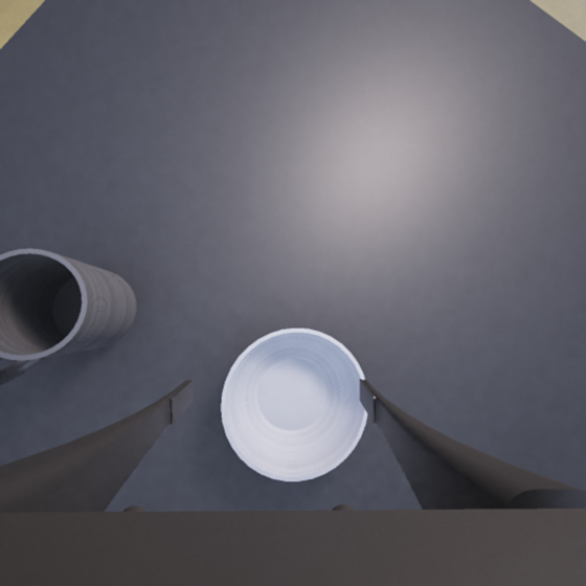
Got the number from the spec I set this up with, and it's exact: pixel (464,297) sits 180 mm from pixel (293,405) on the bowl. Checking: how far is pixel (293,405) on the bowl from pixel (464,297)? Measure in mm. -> 180
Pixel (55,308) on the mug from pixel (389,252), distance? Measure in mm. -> 272
